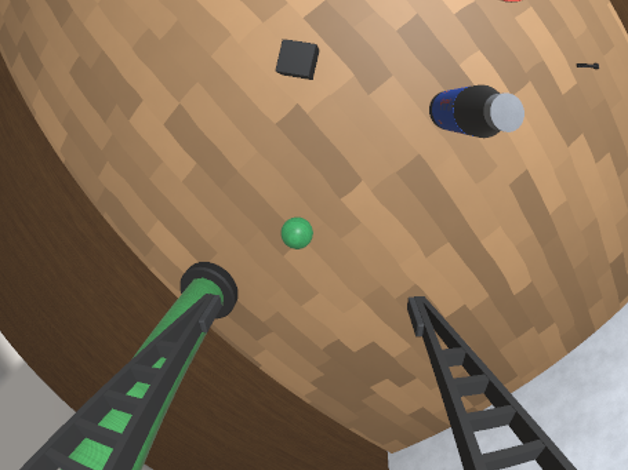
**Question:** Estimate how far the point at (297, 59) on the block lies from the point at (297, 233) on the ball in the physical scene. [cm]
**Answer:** 19.6 centimeters.

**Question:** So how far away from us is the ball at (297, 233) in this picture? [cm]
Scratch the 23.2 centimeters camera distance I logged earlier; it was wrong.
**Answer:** 37.1 centimeters.

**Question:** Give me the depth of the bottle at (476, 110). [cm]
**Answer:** 21.5 centimeters.

